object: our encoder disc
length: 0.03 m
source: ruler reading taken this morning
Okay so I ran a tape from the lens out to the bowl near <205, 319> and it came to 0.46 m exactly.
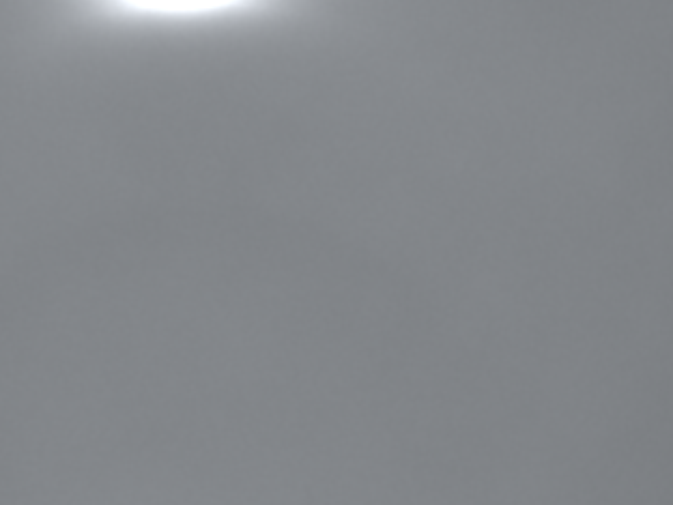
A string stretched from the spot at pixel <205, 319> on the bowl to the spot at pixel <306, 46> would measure 0.03 m.
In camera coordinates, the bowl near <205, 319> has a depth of 0.46 m.
